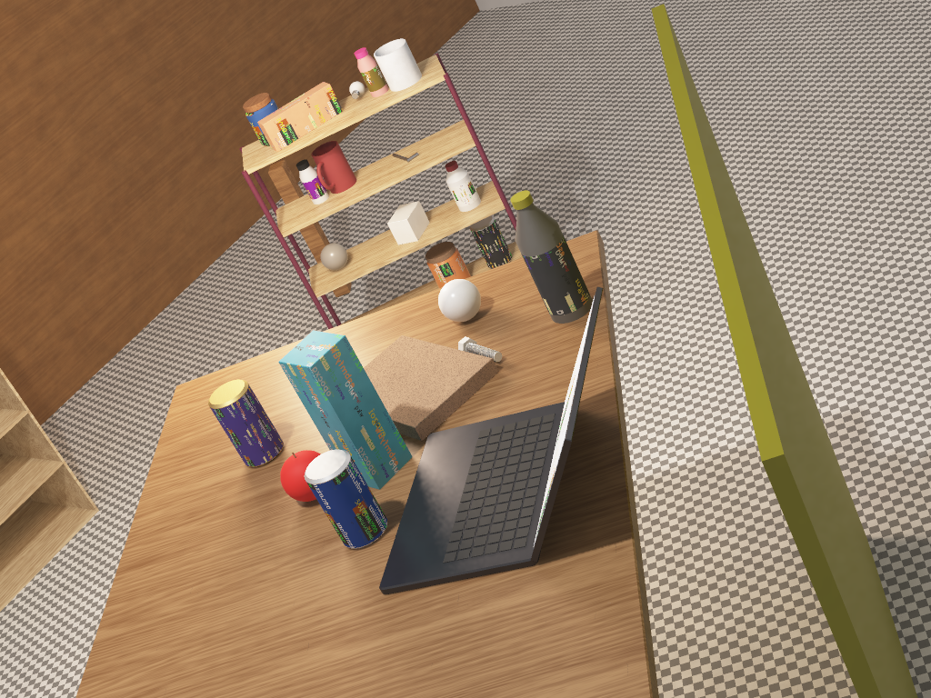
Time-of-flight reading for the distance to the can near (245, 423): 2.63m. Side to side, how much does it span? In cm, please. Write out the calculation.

Distance ≈ 263.0 cm (your figure)
Opposite edges: (227, 434), (264, 412)
Span in pixels = √((264 − 227)² + (434 − 412)²) = 43 px
Focal length ≈ 1560 px
Real span = distance × span in pixels ÷ focal length = 263.0 × 43 ÷ 1560 = 7.2 cm
